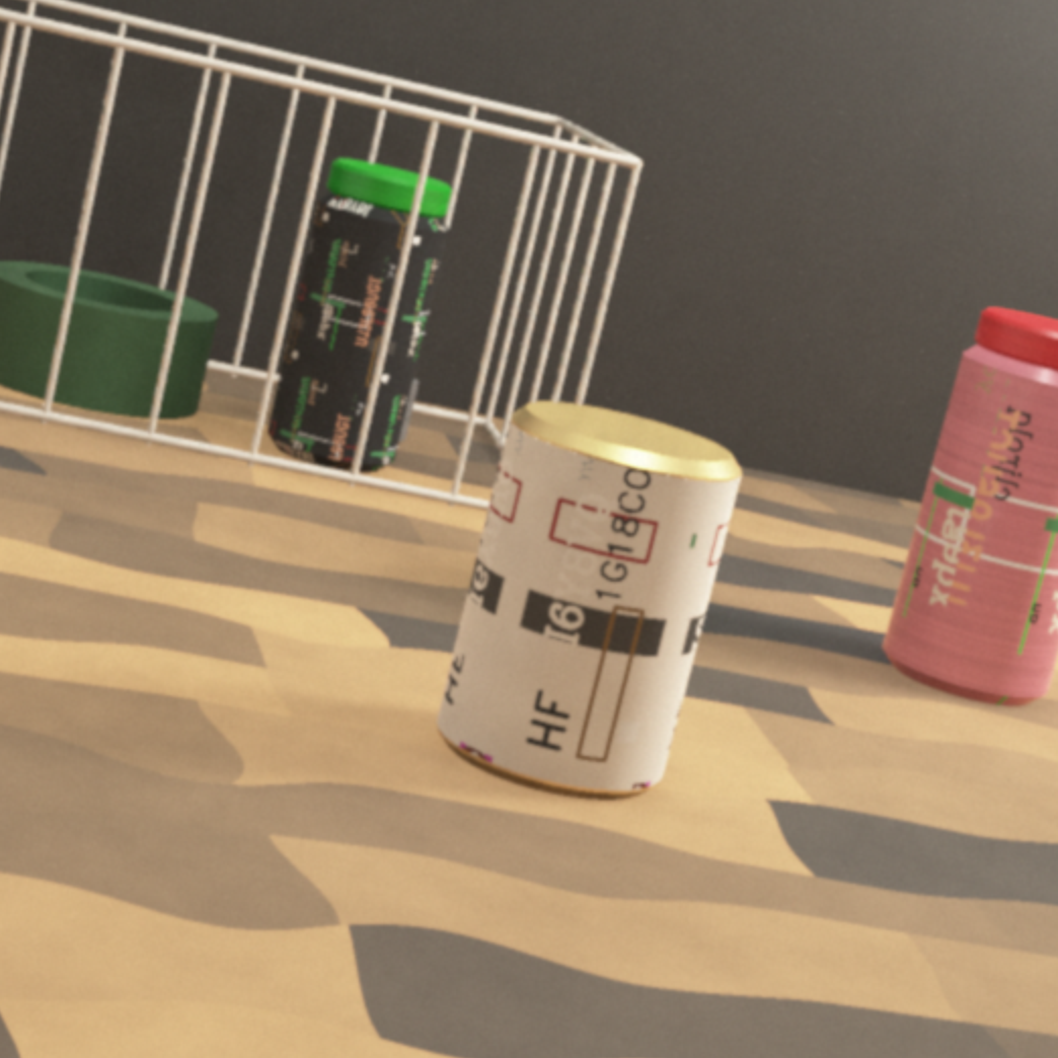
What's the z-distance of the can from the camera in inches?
Estimated at 30.1 in.

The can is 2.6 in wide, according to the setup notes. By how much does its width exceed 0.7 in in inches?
It works out to 1.9 in.

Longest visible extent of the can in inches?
4.4 in.

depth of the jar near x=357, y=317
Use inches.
The camera is 42 in from the jar near x=357, y=317.

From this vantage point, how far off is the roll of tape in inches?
Depth: 42.4 in.

